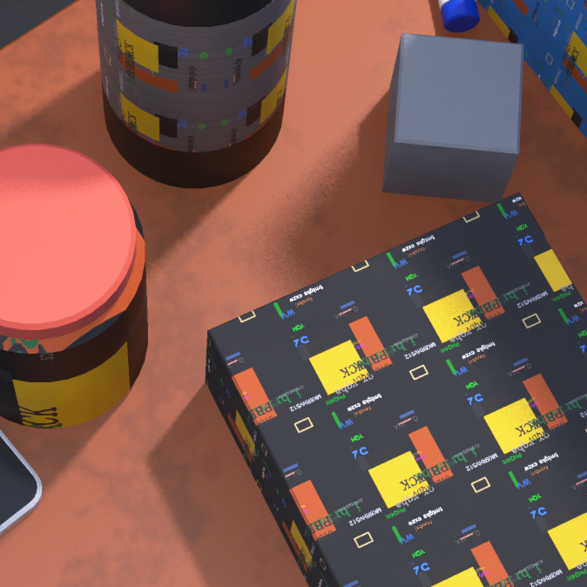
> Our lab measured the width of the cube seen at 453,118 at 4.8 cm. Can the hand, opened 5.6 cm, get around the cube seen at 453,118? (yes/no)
yes
